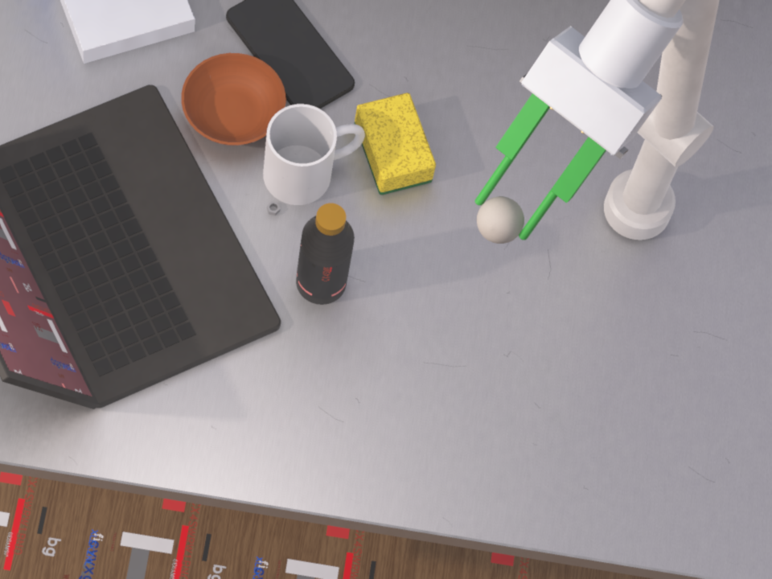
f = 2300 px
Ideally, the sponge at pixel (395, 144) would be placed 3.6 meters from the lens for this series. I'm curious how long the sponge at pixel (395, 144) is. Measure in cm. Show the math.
Distance from the camera ≈ 248.8 cm
Endpoints: (379, 99), (410, 187)
Span in pixels = sqrt((410 - 379)^2 + (187 - 99)^2) = 93 px
True span = distance from the camera * span in pixels / focal length = 248.8 * 93 / 2300 = 10.1 cm
